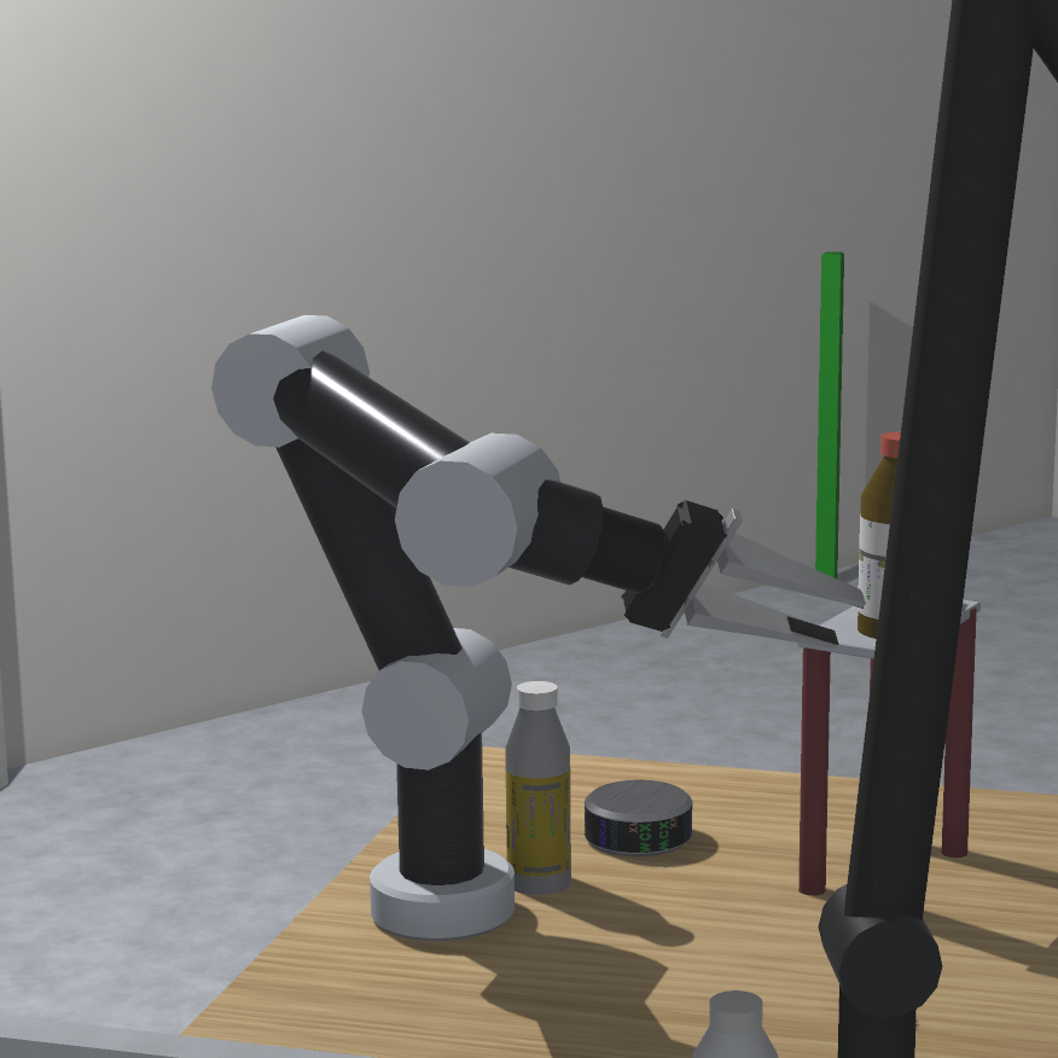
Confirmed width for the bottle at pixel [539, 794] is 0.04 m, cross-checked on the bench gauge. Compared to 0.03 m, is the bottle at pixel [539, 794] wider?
yes
